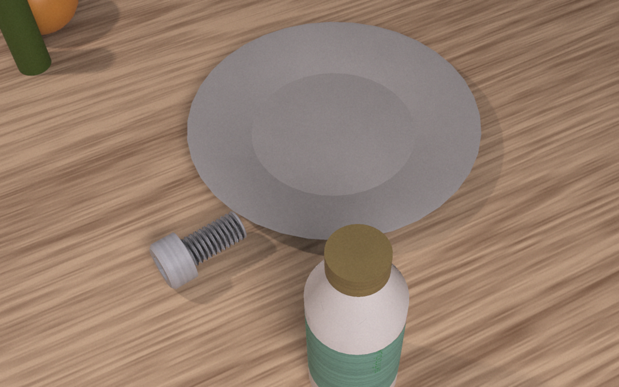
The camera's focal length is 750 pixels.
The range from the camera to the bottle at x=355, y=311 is 0.34m.
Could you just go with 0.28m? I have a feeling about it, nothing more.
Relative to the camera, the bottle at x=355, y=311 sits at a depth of 0.34m.
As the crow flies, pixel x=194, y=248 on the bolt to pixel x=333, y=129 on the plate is 0.14m.
